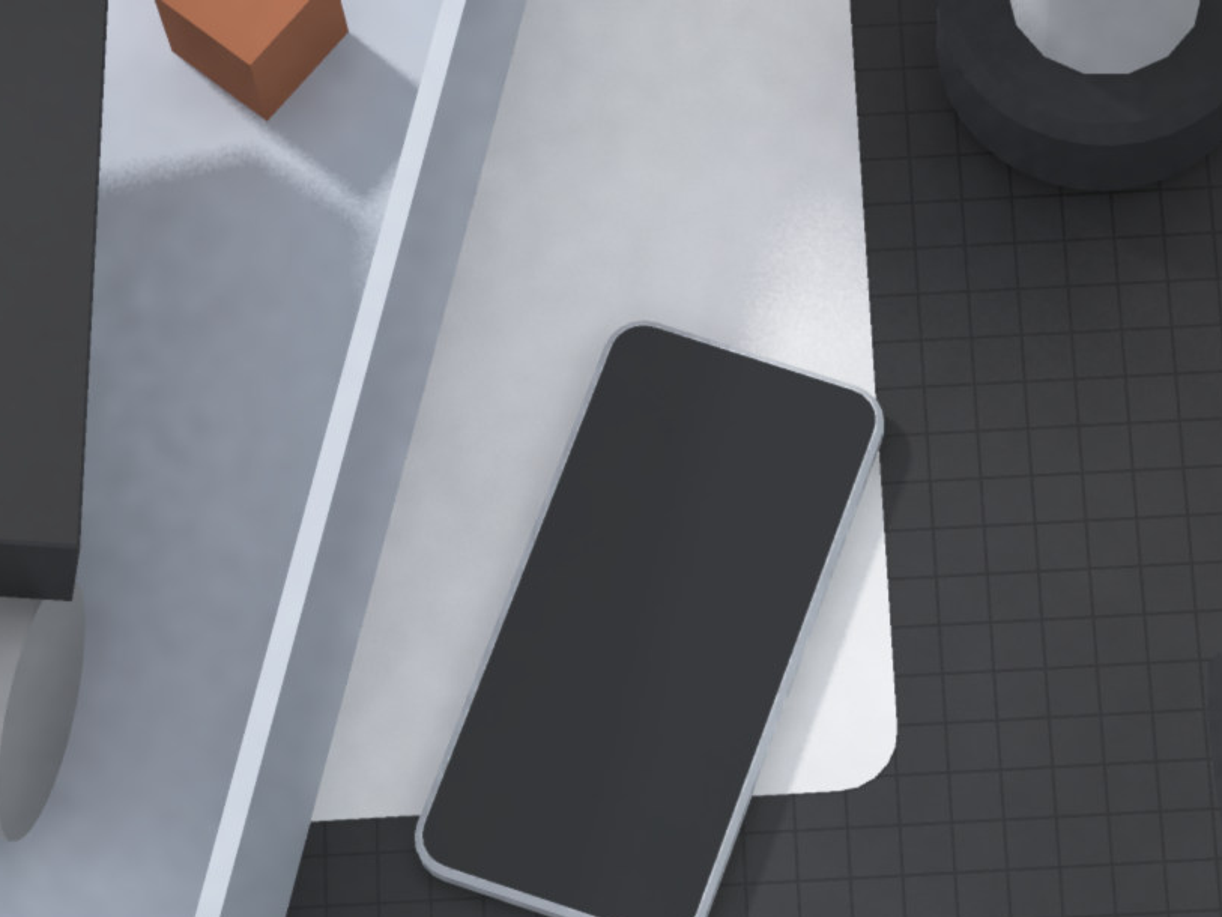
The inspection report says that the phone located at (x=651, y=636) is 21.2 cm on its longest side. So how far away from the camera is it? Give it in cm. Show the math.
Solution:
Real size ≈ 21.2 cm (given)
Edge pixels: (546, 914), (751, 354)
Size in pixels = √((751 − 546)² + (914 − 354)²) = 596 px
Focal length ≈ 4340 px
Distance from the camera = focal length × real size ÷ size in pixels = 4340 × 21.2 ÷ 596 = 154.4 cm
